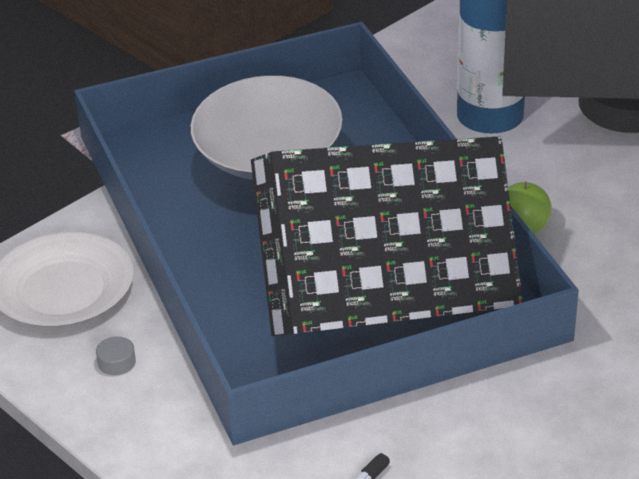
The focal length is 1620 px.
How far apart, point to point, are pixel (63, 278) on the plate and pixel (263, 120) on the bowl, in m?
0.33 meters
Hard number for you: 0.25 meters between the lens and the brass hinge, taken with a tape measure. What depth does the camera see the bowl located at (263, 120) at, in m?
2.03 meters
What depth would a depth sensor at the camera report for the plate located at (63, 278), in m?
1.9 meters
